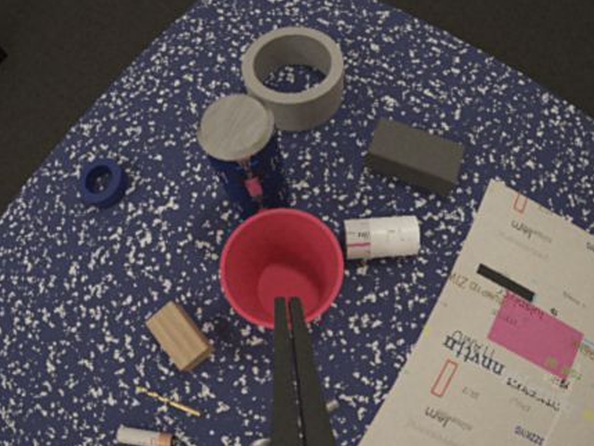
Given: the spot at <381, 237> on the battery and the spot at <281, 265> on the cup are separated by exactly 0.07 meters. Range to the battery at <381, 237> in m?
0.28
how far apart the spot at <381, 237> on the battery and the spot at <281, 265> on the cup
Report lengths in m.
0.07
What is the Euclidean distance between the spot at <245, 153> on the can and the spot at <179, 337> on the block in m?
0.129
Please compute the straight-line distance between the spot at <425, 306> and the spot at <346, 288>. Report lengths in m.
0.055
